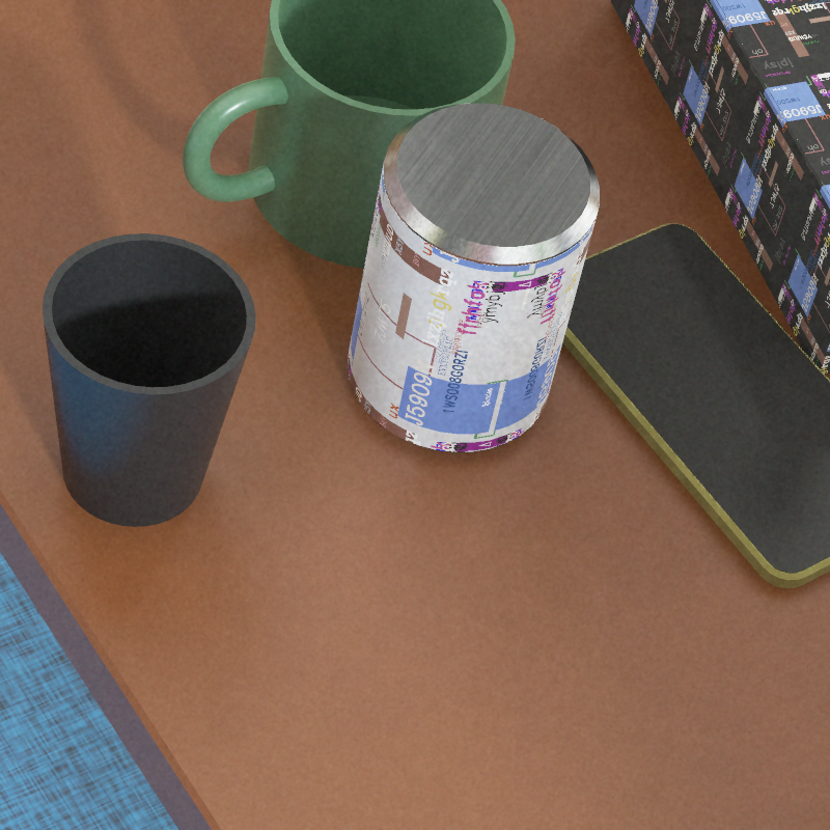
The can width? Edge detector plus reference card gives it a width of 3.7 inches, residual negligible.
3.7 inches
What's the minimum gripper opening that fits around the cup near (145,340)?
3.3 inches
